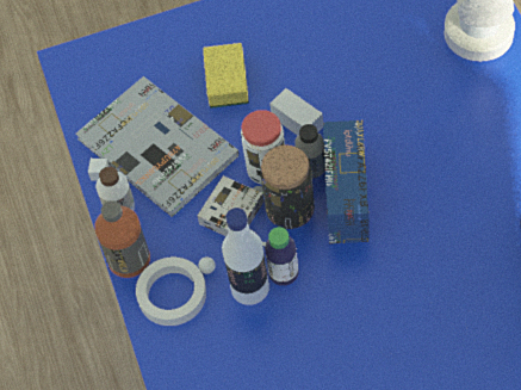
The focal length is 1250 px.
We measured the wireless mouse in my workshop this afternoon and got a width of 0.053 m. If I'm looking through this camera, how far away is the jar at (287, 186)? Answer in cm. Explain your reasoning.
Actual span ≈ 7.8 cm
Edges: (262, 190), (312, 183)
Apparent span = √((312 − 262)² + (190 − 183)²) = 50 px
Depth = focal length × actual span ÷ apparent span = 1250 × 7.8 ÷ 50 = 195.0 cm
